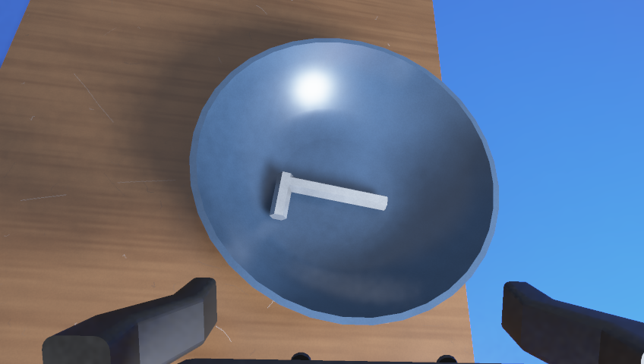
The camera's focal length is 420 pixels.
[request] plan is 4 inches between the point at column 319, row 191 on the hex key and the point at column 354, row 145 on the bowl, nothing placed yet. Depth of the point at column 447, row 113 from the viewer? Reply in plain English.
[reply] Roughly 9.4 inches.
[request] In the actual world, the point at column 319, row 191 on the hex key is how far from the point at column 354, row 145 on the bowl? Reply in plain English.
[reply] Estimated: 1.7 inches.
